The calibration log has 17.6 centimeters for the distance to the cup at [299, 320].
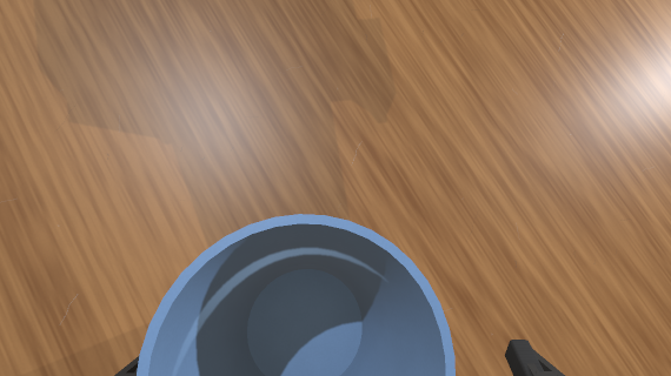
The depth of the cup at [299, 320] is 17.6 centimeters.
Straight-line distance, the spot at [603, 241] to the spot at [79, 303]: 28 centimeters.
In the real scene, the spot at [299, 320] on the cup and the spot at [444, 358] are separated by 8.9 centimeters, point to point.
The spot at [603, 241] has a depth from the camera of 20.1 centimeters.
